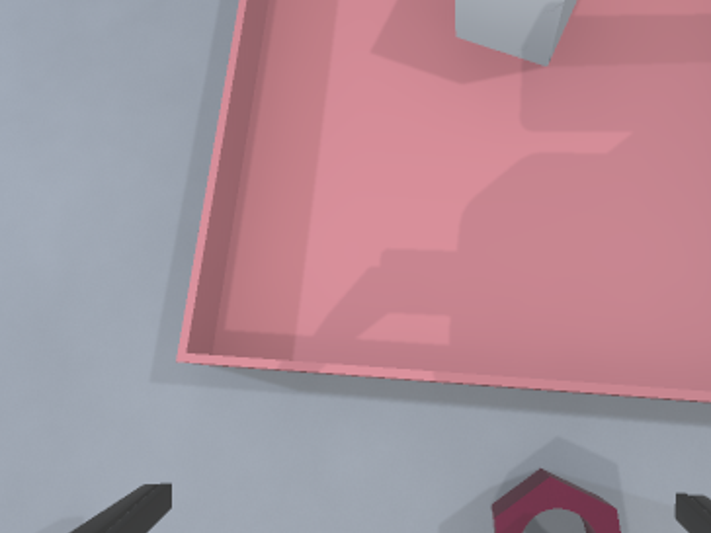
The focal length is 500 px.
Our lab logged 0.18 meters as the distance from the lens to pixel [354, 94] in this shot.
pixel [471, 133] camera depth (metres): 0.167
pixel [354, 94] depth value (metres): 0.18
